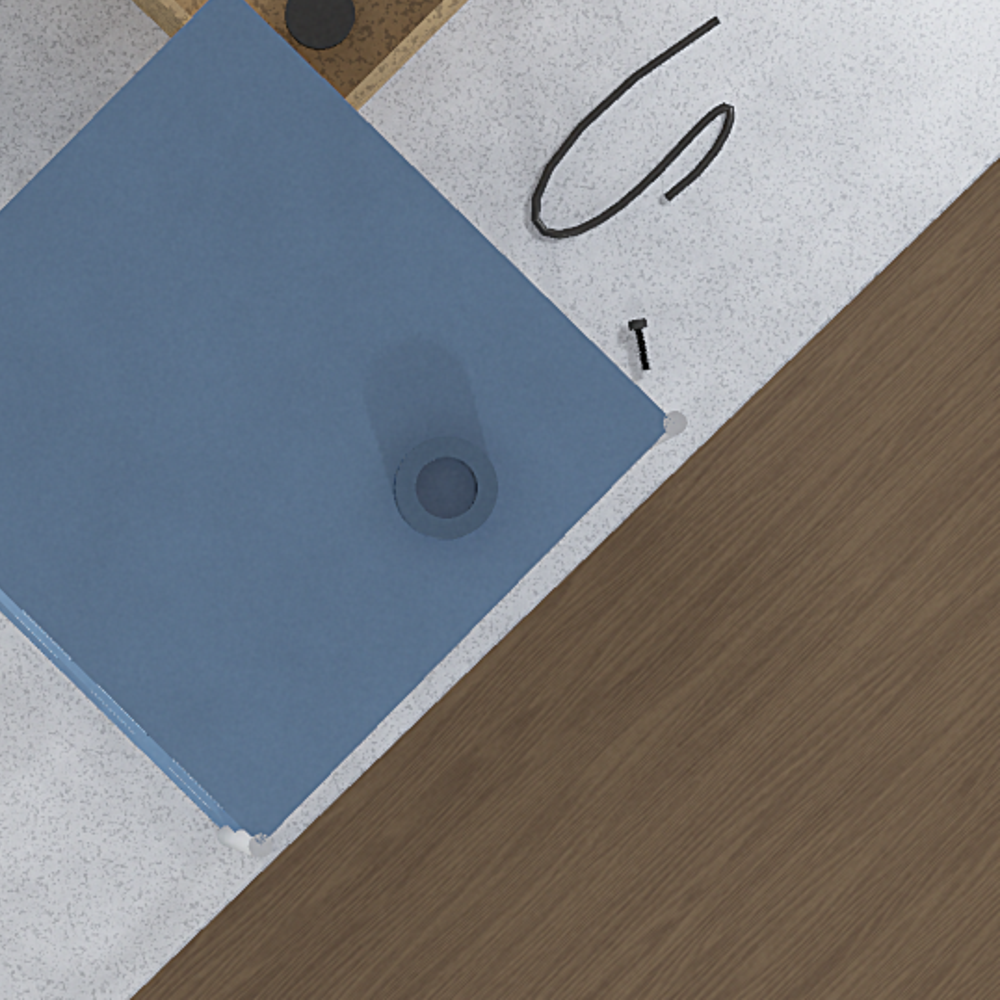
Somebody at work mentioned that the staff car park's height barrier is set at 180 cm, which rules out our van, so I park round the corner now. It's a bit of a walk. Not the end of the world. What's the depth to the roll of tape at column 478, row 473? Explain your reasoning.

Physical span ≈ 5.3 cm
Edge pixels: (394, 488), (497, 488)
Apparent span = 497 − 394 = 103 px
Focal length ≈ 6670 px
Depth = focal length × physical span / apparent span = 6670 × 5.3 / 103 = 343.2 cm
